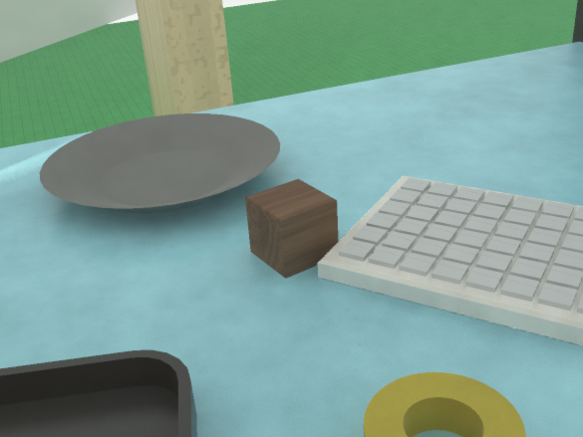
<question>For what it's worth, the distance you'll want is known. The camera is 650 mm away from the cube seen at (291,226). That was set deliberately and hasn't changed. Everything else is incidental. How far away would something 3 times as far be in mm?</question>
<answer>1950</answer>
